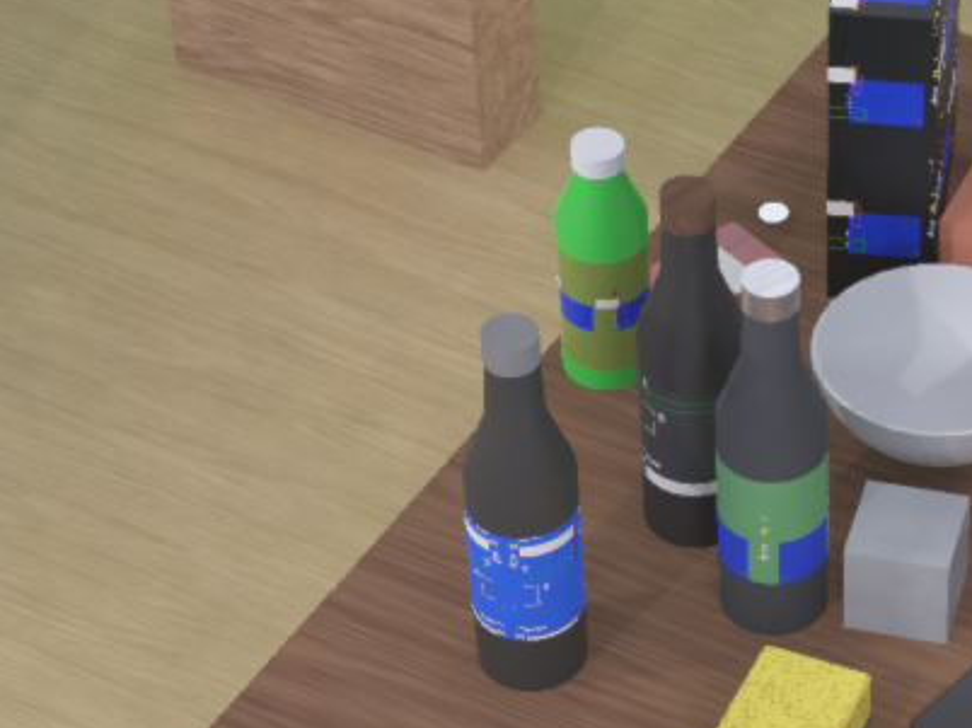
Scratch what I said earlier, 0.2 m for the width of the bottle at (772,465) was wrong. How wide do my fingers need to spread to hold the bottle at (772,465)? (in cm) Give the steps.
Distance ~ 206.7 cm
Opposite edges: (716, 447), (828, 447)
Apparent size = 828 - 716 = 112 px
Focal length ~ 3930 px
Actual size = distance * apparent size / focal length = 206.7 * 112 / 3930 = 5.9 cm
